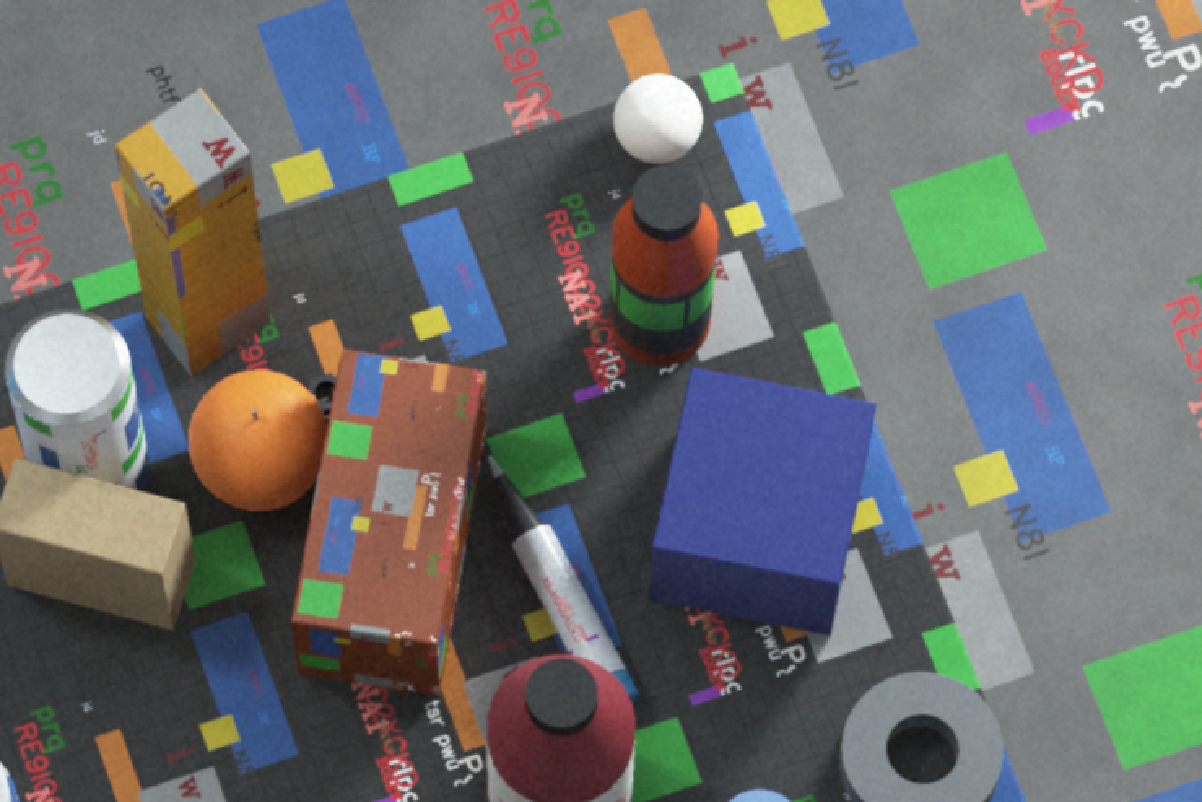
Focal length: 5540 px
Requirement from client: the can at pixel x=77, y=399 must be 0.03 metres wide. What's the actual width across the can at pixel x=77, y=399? 0.05 metres
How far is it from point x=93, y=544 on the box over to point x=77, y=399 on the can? 0.07 metres
